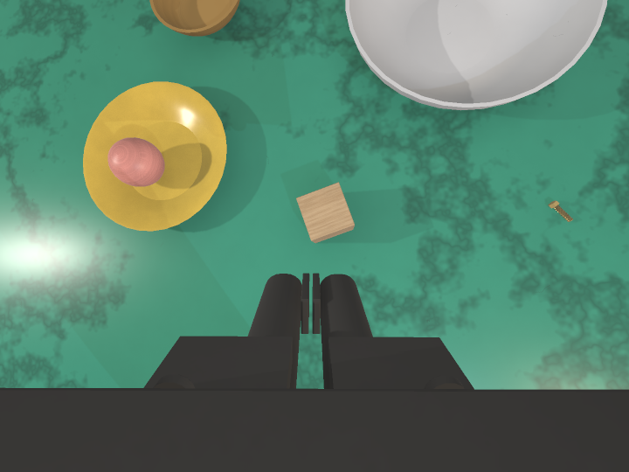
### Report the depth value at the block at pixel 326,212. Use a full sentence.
Measured from the camera, the block at pixel 326,212 is 0.212 meters away.

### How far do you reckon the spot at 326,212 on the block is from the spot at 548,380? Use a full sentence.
A straight line from the spot at 326,212 on the block to the spot at 548,380 would be 0.224 meters long.

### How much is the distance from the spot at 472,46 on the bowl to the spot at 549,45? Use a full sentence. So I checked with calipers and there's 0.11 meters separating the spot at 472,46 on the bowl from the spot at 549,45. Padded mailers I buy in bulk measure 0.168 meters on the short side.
The direct distance between the spot at 472,46 on the bowl and the spot at 549,45 works out to 0.11 meters.

